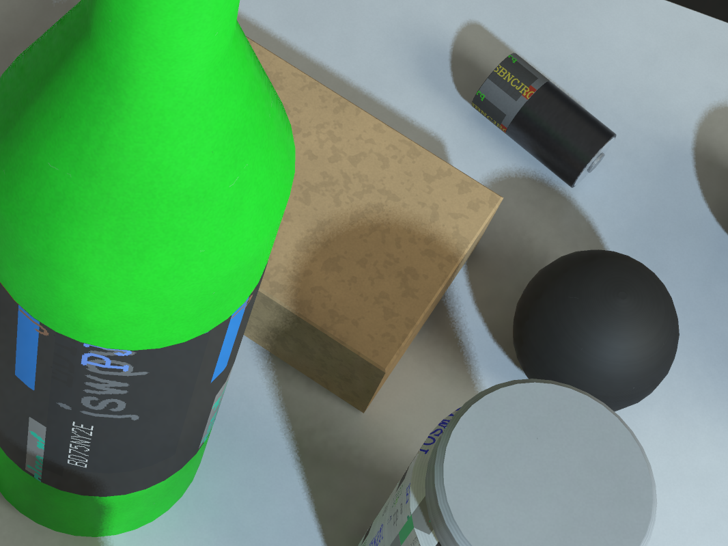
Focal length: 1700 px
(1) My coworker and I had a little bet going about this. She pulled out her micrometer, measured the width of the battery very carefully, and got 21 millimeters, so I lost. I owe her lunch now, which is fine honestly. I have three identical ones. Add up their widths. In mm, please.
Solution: 63 millimeters
